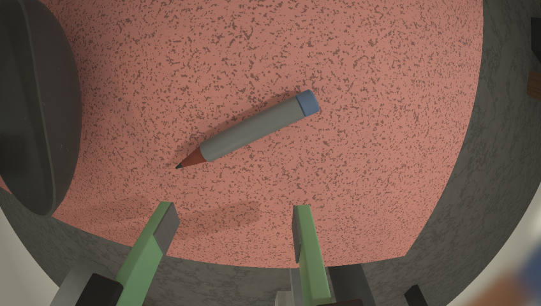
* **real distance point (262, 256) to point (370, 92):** 17 centimeters
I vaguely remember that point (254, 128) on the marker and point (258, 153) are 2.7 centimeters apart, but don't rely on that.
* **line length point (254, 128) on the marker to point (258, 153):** 2.6 centimeters
